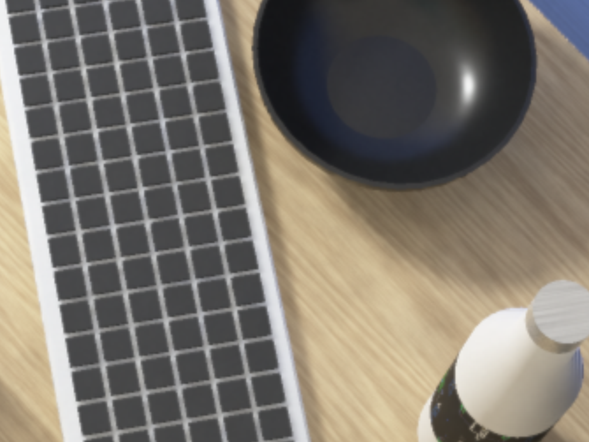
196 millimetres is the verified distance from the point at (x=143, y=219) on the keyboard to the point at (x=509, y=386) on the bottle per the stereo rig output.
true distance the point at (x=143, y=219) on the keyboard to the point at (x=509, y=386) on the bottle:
196 millimetres.
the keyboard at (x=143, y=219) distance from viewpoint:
1004 millimetres.
